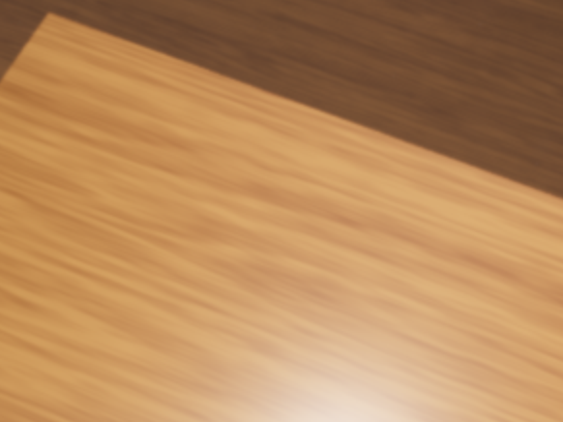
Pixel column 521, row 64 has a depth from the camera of 1.805m.
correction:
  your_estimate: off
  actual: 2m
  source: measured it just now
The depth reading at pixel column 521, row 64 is 2m.
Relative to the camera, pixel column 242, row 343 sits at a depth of 0.584m.
